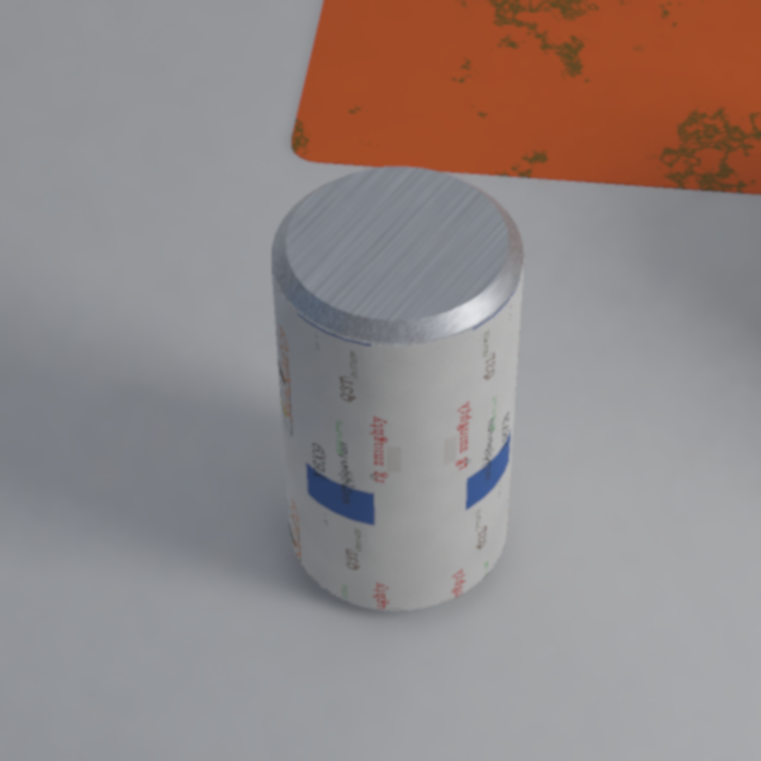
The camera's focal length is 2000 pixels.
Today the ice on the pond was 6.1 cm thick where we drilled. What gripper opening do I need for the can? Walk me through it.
Depth ~ 54.0 cm
Opposite edges: (280, 388), (515, 388)
Apparent size = 515 - 280 = 235 px
Actual size = depth * apparent size / focal length = 54.0 * 235 / 2000 = 6.3 cm
